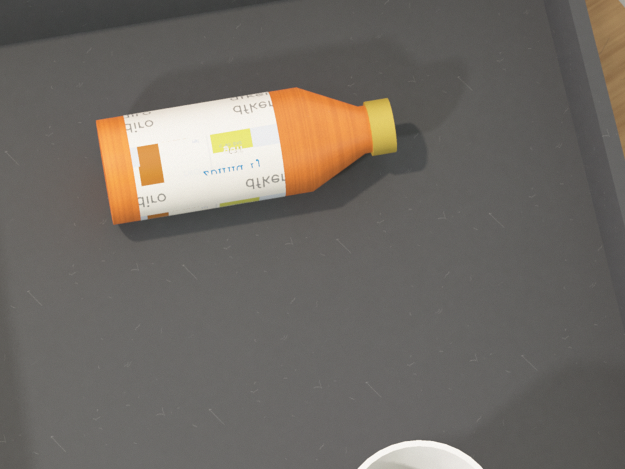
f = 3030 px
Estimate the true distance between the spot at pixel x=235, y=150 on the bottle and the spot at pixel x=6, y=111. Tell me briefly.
Just about 15 cm.
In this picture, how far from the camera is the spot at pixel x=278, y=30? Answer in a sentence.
It's 172 cm away.
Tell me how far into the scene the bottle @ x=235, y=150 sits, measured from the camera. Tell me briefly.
Estimated at 162 cm.
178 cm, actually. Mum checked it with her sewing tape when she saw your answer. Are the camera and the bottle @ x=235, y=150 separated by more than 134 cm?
yes
